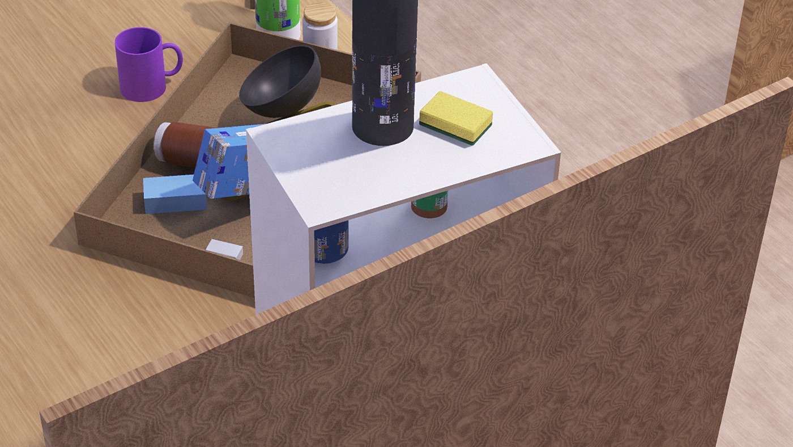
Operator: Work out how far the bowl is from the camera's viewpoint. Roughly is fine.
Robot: 3.1 m
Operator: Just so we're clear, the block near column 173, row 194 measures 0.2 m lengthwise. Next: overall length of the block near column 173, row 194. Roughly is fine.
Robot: 0.2 m
